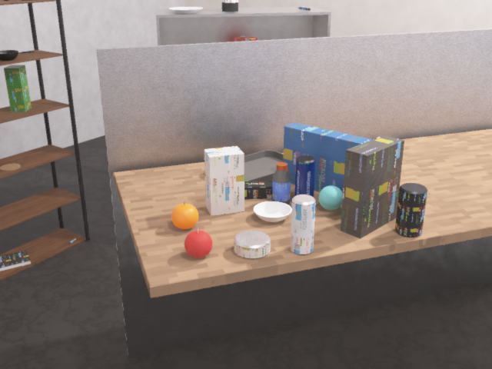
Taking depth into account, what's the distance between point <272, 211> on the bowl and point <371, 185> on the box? 0.29 meters
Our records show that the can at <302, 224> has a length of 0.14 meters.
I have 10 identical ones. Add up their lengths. 1.4 meters
